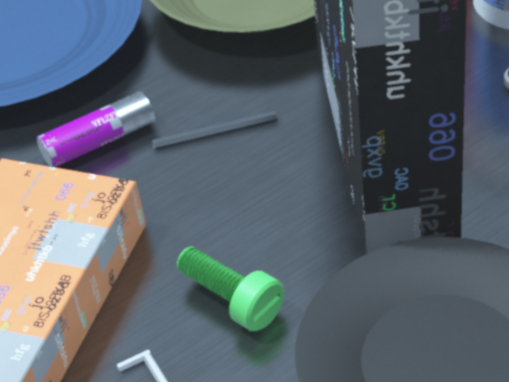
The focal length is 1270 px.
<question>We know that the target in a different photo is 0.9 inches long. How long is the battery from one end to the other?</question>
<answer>2.8 inches</answer>
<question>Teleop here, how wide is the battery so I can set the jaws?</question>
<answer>0.8 inches</answer>
